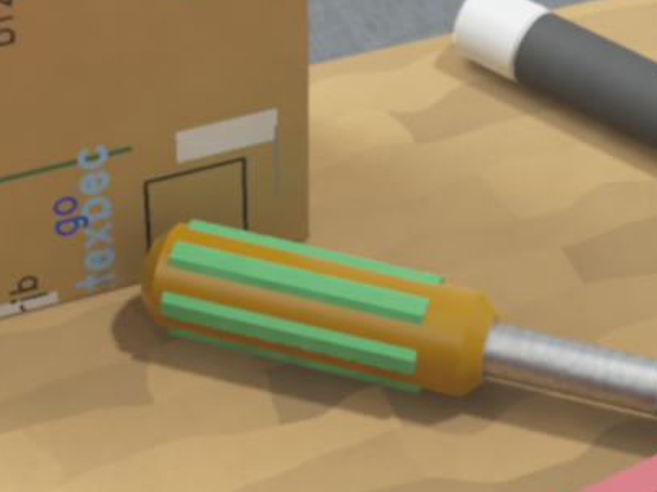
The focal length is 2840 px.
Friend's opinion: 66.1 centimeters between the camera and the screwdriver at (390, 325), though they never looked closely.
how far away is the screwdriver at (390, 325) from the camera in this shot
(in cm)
45.3
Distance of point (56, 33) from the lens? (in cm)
44.3
